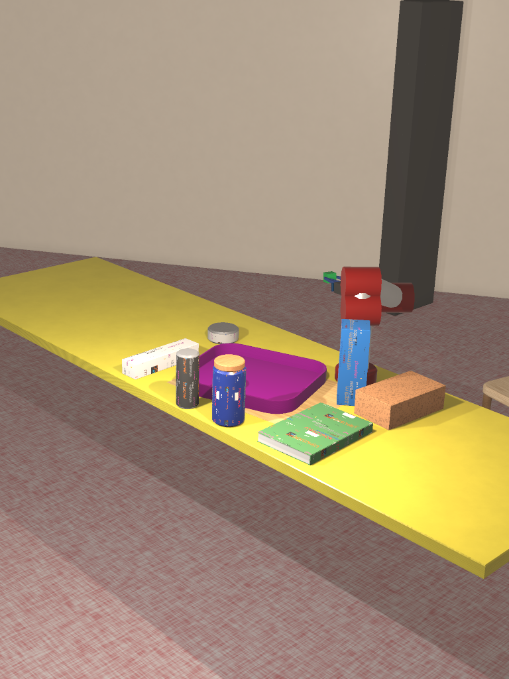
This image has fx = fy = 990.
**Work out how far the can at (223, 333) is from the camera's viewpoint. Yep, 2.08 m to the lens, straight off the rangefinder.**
2.08 m

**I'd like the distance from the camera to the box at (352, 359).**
approximately 1.79 m

